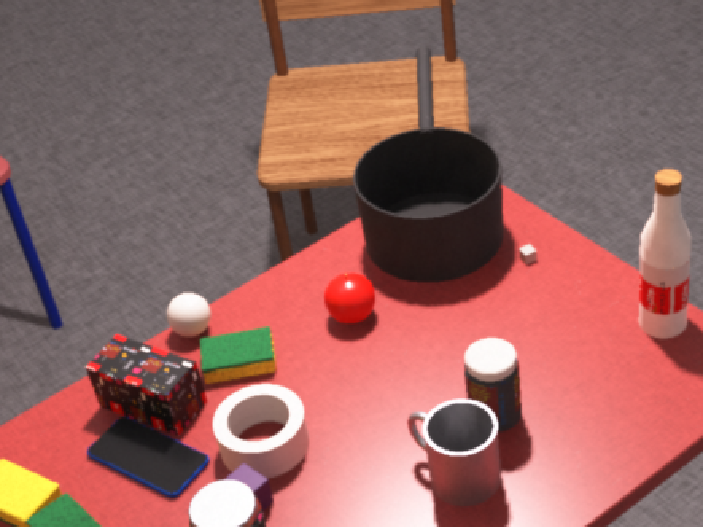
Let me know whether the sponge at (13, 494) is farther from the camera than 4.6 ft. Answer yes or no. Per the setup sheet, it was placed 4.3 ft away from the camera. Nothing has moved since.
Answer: No
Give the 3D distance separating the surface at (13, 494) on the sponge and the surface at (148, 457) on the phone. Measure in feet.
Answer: 0.4
